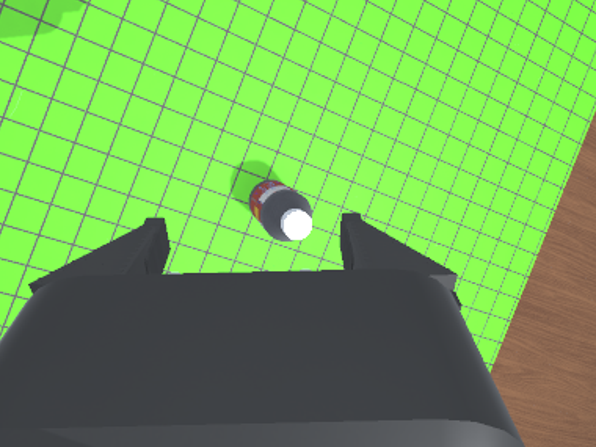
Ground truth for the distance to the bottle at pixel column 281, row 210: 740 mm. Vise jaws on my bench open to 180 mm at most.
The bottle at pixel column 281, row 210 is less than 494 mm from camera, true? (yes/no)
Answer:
no
